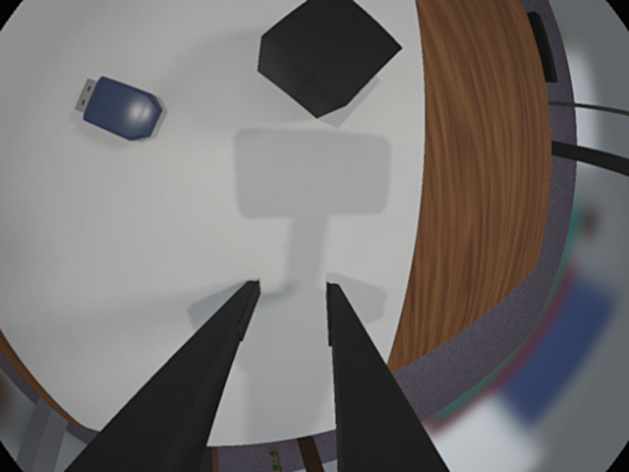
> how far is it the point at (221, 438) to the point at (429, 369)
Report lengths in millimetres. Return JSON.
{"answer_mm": 2511}
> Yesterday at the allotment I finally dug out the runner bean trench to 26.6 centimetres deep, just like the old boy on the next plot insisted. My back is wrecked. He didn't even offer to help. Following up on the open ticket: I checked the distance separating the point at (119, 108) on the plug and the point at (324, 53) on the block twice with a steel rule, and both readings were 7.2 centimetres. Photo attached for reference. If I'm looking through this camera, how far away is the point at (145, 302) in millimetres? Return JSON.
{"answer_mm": 89}
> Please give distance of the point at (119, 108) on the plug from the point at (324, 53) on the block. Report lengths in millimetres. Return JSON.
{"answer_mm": 72}
